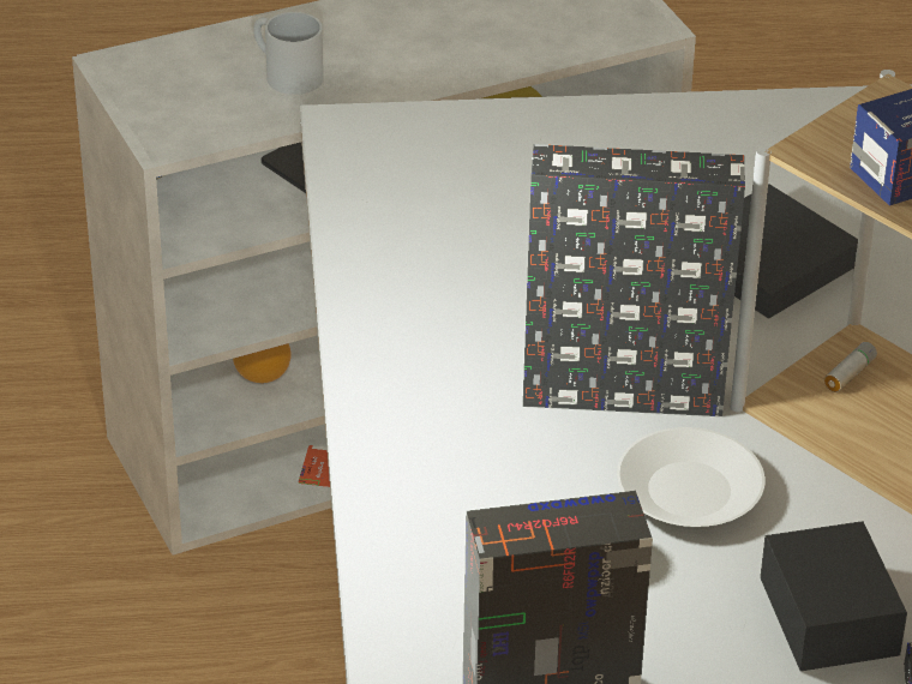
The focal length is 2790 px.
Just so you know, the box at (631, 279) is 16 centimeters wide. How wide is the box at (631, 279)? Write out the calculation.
True span = 16.0 cm (your figure)
Answer: 16.0 cm
